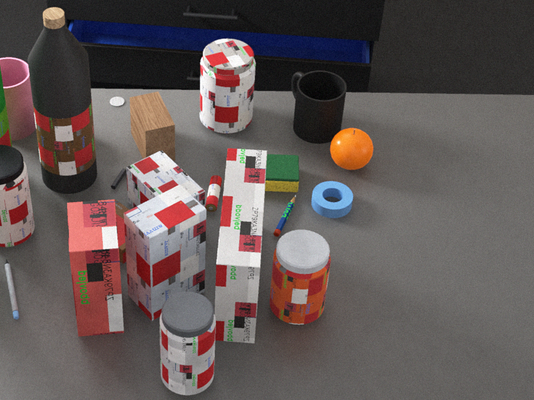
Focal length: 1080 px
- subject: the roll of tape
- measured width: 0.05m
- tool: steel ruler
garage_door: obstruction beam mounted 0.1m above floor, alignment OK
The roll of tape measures 0.05m across.
